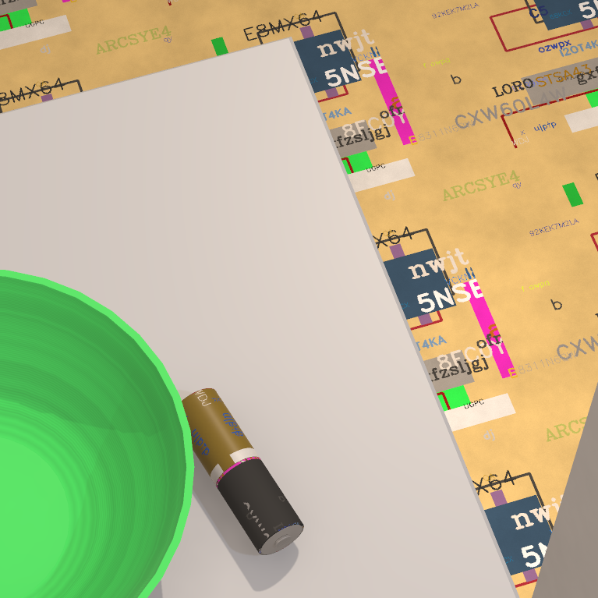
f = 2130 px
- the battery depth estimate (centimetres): 84.4
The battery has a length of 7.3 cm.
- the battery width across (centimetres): 2
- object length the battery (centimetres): 7.3
